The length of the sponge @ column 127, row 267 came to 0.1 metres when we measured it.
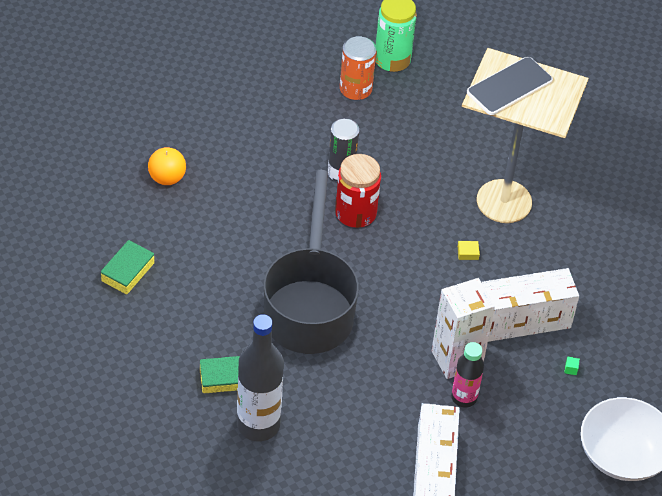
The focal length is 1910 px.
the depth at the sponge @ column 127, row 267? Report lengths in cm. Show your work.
Actual size = 10.0 cm (your figure)
Edge pixels: (111, 285), (144, 248)
Size in the image = √((144 − 111)² + (285 − 248)²) = 50 px
Distance from the camera = focal length × actual size / size in the image = 1910 × 10.0 / 50 = 382.0 cm
